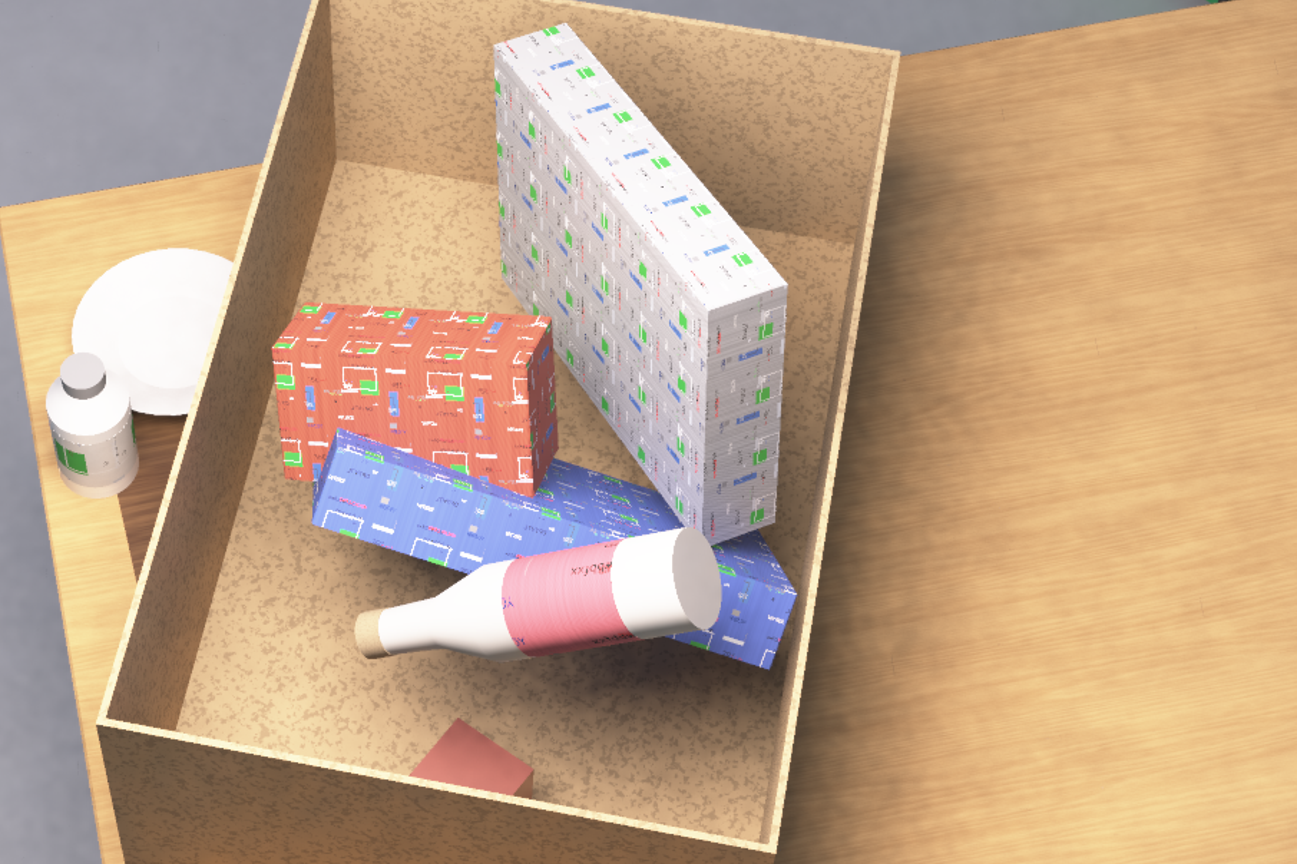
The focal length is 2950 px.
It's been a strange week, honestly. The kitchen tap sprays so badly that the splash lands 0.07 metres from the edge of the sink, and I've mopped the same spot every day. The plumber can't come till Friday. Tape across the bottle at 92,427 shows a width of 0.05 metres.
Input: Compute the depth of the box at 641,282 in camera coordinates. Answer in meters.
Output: The camera is 1.63 metres from the box at 641,282.
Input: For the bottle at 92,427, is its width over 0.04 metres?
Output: yes
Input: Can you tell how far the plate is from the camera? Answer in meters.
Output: The depth is 1.94 metres.
